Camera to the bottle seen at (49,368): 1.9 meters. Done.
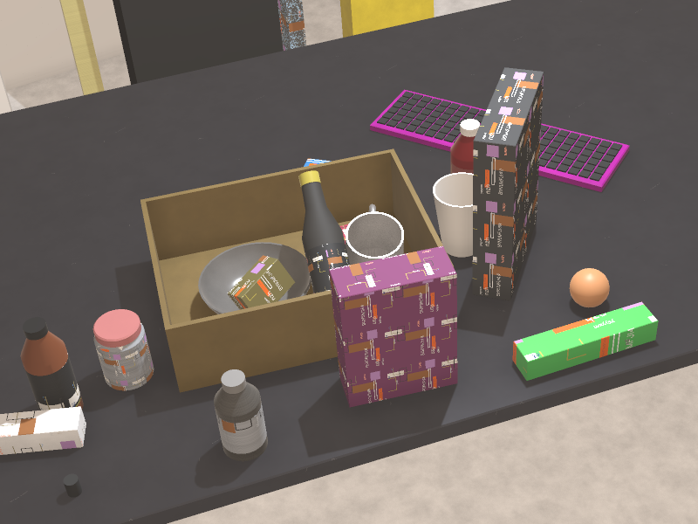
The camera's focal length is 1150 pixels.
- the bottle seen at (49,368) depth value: 1.9 meters.
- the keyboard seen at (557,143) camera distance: 2.5 meters.
